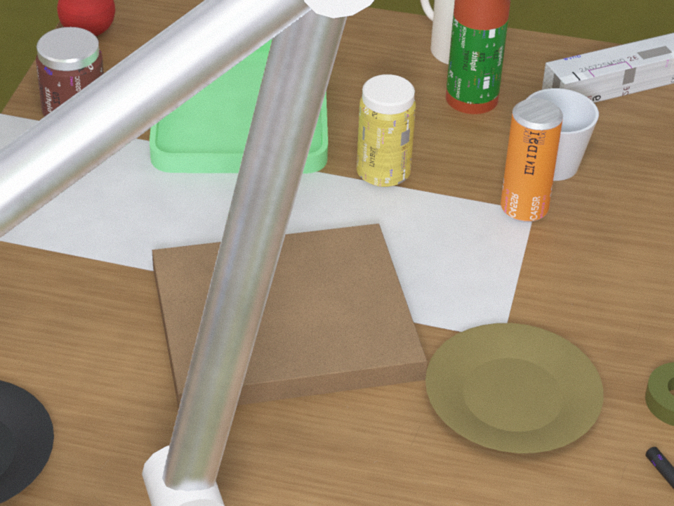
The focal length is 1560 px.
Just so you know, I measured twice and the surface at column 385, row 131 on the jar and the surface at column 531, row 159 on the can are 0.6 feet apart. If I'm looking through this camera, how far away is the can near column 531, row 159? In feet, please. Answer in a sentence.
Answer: That's 6.1 feet.
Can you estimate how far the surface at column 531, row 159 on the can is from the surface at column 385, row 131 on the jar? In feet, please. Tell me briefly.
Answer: 0.6 feet
